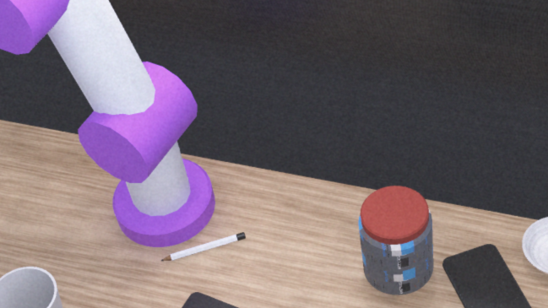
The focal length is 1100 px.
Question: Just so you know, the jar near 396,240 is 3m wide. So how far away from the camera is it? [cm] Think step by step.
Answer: 3m can't be right, so I'll go by the picture.
Physical size ≈ 8.4 cm
Edge pixels: (360, 244), (432, 236)
Apparent size = √((432 − 360)² + (244 − 236)²) = 72 px
Distance = focal length × physical size ÷ apparent size = 1100 × 8.4 ÷ 72 = 128.3 cm
